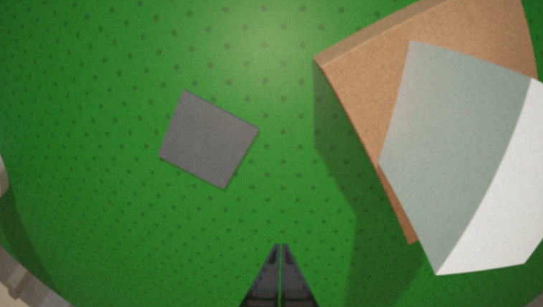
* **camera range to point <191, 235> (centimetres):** 23.1
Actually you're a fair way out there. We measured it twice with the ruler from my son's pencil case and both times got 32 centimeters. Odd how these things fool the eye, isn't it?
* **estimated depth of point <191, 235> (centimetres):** 32
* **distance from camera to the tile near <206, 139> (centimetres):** 25.4
